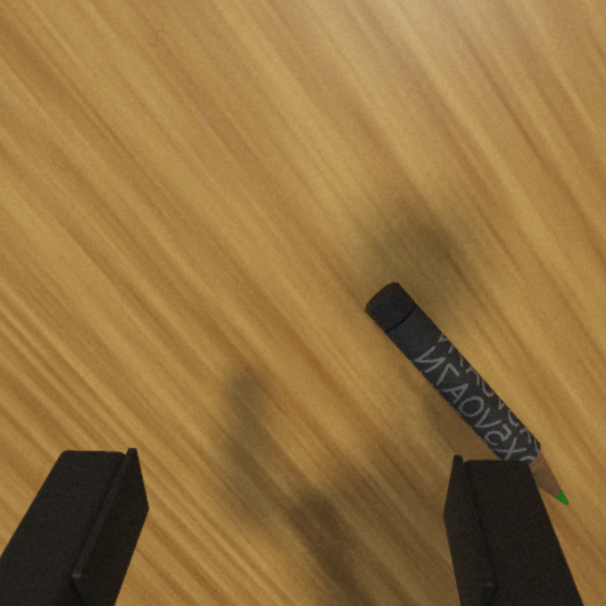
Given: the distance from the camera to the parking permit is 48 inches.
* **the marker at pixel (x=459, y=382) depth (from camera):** 7.7 inches
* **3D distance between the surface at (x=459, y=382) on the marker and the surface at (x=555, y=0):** 4.8 inches
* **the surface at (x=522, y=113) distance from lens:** 7 inches
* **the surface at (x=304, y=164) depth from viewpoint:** 7.8 inches
